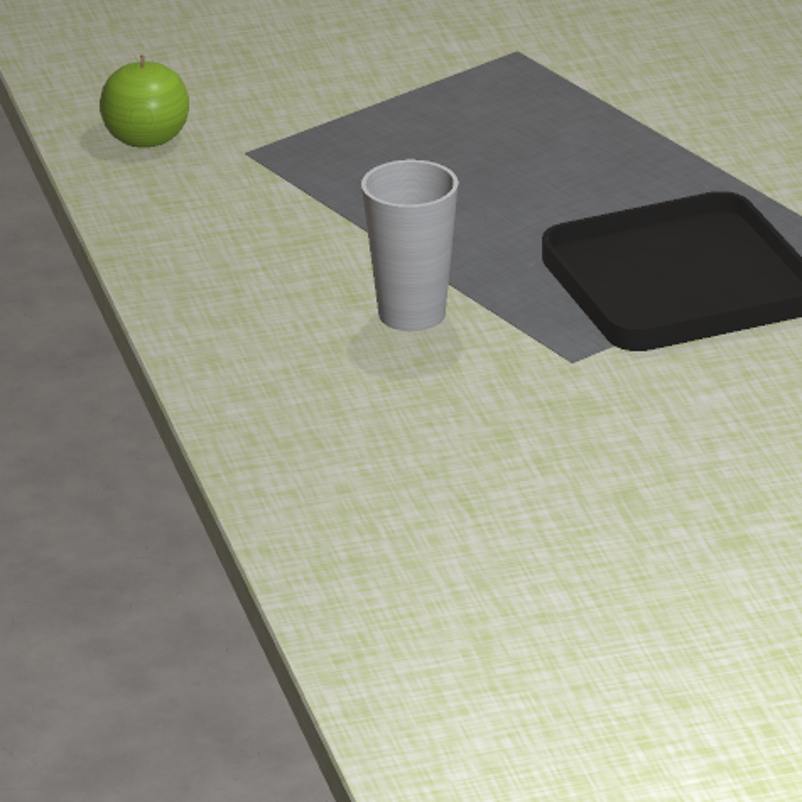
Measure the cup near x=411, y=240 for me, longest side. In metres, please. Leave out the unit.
0.12

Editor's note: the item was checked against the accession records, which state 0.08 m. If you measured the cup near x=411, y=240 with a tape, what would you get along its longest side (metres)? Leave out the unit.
0.08

